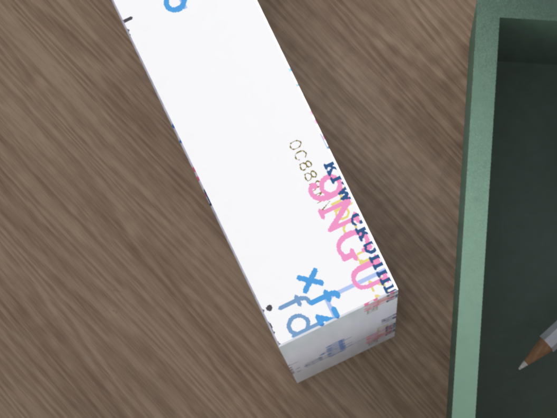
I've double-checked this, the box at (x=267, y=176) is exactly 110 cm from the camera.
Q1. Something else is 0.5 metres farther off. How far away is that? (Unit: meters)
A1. 1.6 metres

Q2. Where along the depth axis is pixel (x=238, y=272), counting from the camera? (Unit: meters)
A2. approx. 1.351 metres

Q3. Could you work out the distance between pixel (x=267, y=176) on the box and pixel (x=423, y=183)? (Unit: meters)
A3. approx. 0.263 metres

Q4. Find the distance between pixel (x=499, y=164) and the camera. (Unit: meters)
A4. approx. 1.35 metres

